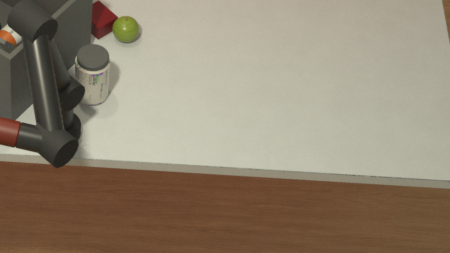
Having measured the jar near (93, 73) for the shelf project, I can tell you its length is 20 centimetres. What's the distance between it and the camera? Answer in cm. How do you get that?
Actual span ≈ 20.0 cm (your figure)
Endpoints: (89, 105), (93, 44)
Span in the image = √((93 − 89)² + (105 − 44)²) = 61 px
Focal length ≈ 1270 px
Distance = focal length × actual span / span in the image = 1270 × 20.0 / 61 = 416.4 cm
